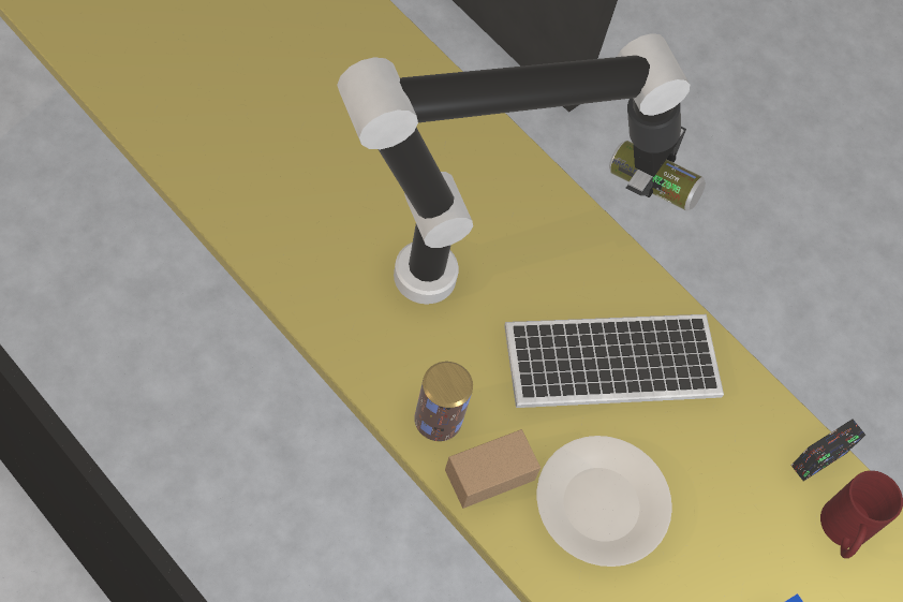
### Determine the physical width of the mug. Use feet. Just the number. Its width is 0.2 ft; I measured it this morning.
0.2

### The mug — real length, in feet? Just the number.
0.3

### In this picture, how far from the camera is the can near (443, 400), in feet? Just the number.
4.7

